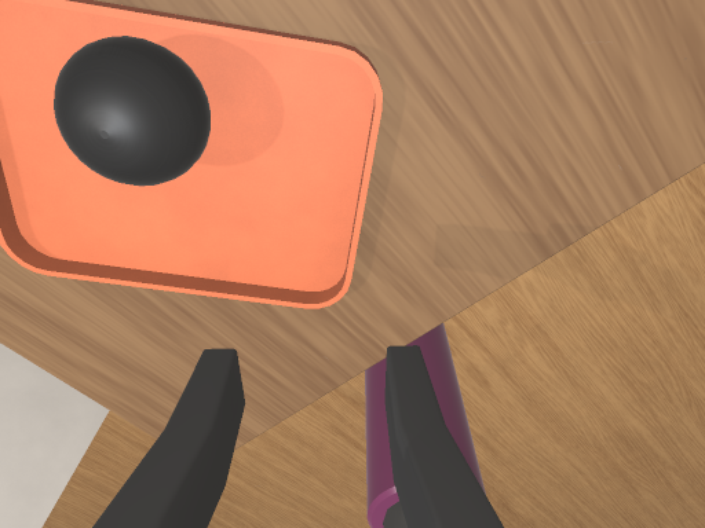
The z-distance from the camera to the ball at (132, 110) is 155 millimeters.
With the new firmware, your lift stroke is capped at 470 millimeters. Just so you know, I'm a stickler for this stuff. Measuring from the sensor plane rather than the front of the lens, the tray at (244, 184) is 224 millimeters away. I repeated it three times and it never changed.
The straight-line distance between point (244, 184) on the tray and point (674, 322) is 1187 millimeters.
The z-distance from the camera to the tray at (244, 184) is 224 millimeters.
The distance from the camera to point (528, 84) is 201 millimeters.
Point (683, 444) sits 1310 millimeters from the camera.
